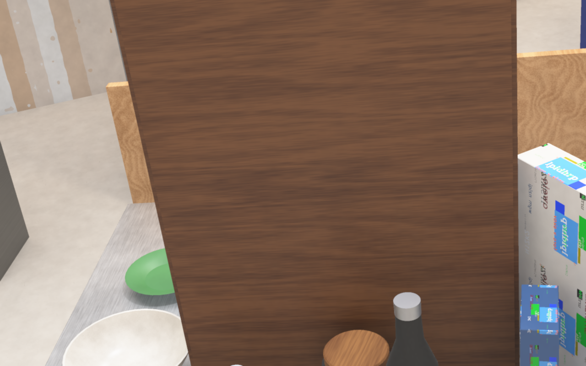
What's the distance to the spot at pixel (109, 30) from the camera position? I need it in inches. Roughly 175.5 inches
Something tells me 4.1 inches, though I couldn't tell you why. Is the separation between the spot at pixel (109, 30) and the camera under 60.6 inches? No
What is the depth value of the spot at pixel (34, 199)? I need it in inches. Roughly 145.1 inches
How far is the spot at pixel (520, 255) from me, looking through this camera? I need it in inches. Roughly 47.1 inches
